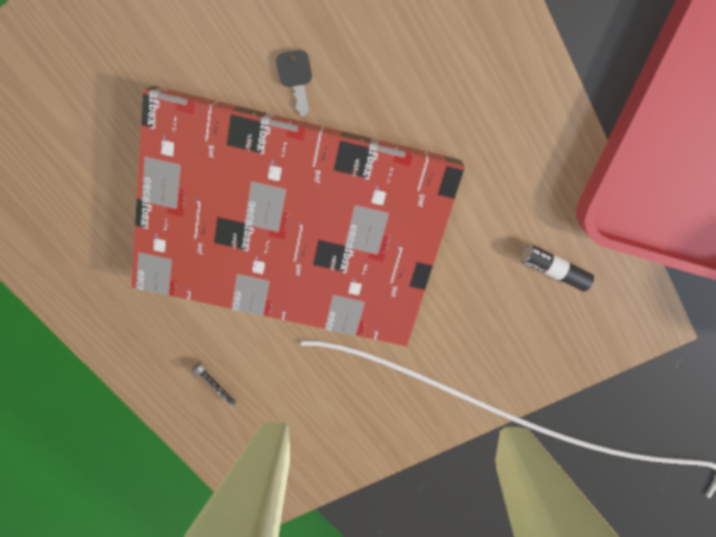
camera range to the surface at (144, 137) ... 34 cm
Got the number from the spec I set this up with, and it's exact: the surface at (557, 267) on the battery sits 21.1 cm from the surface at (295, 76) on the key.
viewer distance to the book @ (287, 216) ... 36 cm
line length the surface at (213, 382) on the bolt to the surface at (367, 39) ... 27.4 cm
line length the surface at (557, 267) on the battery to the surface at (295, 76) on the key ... 21.1 cm
